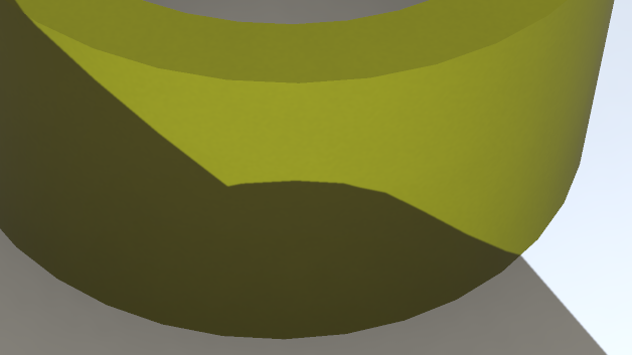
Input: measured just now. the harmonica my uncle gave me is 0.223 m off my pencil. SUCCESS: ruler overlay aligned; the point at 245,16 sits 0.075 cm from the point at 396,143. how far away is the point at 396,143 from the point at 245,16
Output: That 0.075 cm doesn't fit this picture. I'd estimate 0.075 m.
